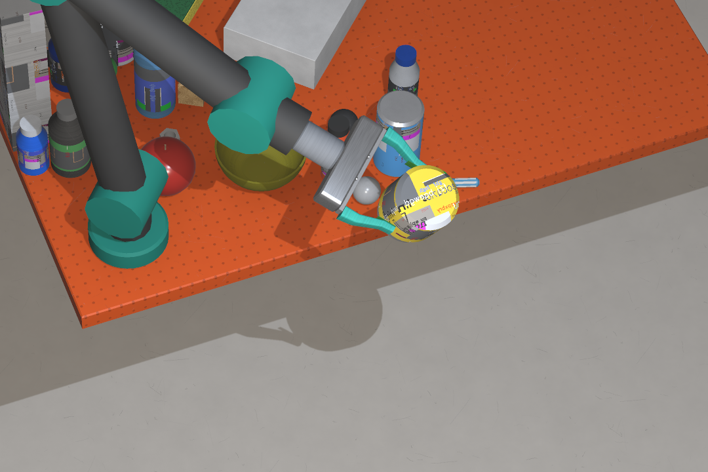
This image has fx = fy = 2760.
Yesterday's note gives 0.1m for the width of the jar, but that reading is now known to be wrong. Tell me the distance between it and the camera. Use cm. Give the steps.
True span ~ 9.6 cm
Edges: (390, 222), (452, 180)
Span in the image = sqrt((452 - 390)**2 + (222 - 180)**2) = 75 px
Depth = focal length * true span / span in the image = 2760 * 9.6 / 75 = 353.3 cm
